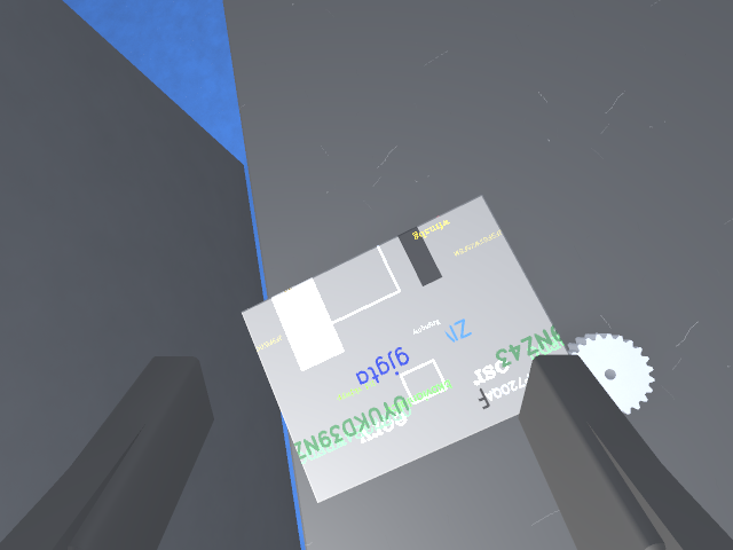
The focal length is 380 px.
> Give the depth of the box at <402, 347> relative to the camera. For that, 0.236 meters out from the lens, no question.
0.236 meters.
